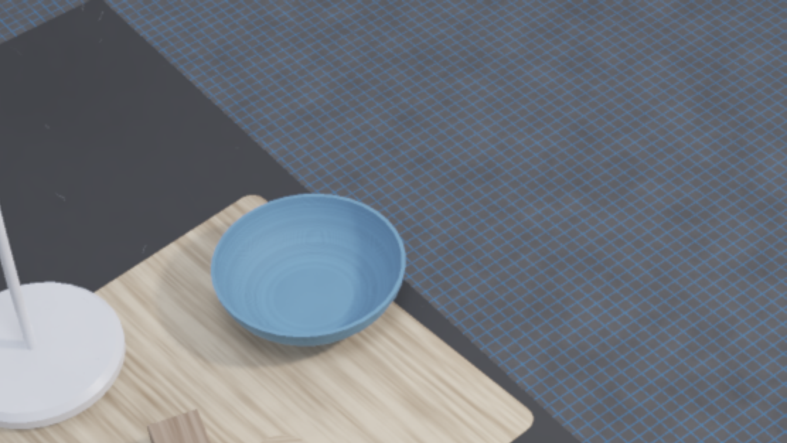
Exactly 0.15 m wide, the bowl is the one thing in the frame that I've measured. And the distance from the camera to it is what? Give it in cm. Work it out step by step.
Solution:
True size = 15.0 cm (your figure)
Edges: (211, 270), (404, 270)
Size in the image = 404 - 211 = 193 px
Focal length ≈ 1690 px
Depth = focal length · true size / size in the image = 1690 · 15.0 / 193 = 131.3 cm
